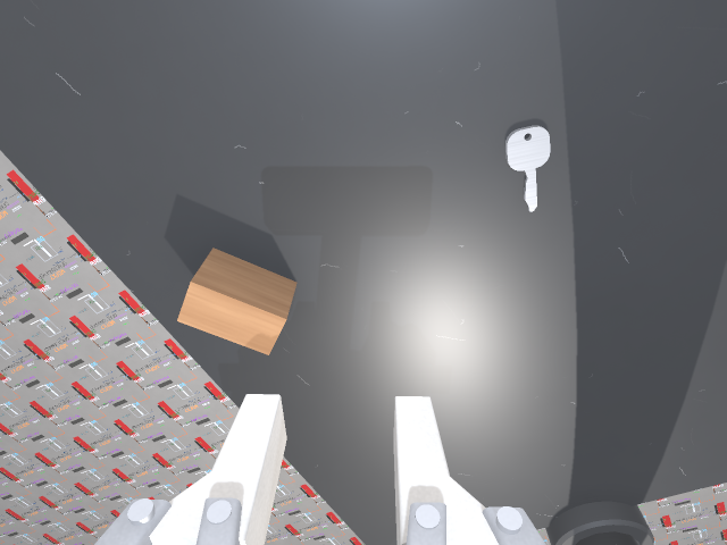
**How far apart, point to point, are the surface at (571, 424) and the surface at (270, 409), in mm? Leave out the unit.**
330

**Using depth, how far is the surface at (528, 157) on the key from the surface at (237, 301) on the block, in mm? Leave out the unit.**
184

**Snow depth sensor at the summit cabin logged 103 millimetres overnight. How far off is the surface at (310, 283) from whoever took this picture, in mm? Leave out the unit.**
302

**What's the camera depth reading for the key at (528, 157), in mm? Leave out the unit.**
252

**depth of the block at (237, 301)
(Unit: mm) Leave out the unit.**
261

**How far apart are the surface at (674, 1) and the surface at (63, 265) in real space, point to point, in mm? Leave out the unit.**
1256

